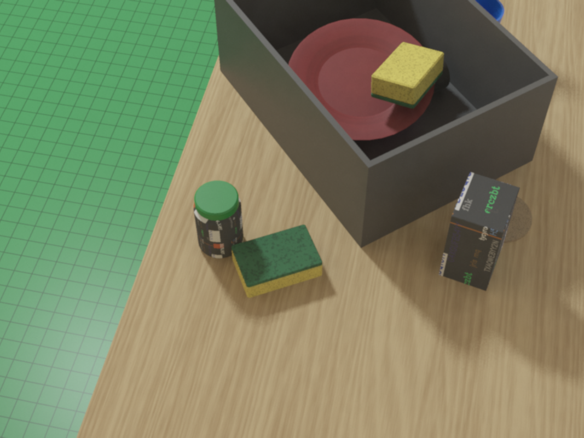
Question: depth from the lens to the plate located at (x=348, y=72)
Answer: around 54.8 inches

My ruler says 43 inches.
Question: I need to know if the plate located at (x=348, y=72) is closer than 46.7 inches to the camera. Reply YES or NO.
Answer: YES

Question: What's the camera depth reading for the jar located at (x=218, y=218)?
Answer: around 37.3 inches

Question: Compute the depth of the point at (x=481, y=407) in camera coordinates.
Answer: around 35.5 inches

